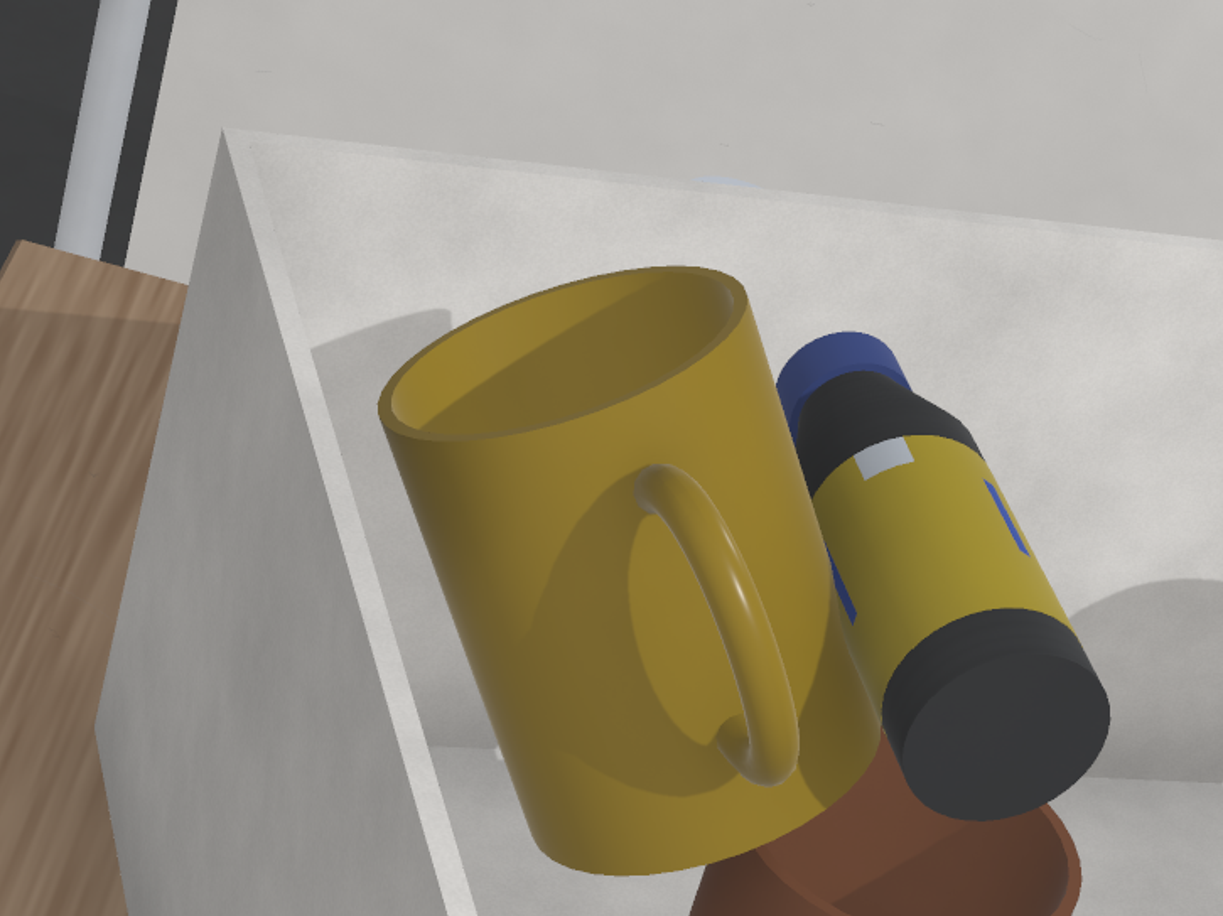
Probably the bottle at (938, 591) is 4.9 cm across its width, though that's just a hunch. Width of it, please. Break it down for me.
Depth ≈ 73.1 cm
Edges: (841, 616), (1020, 526)
Size in pixels = √((1020 − 841)² + (616 − 526)²) = 200 px
Focal length ≈ 3460 px
Real size = depth × size in pixels ÷ focal length = 73.1 × 200 ÷ 3460 = 4.2 cm
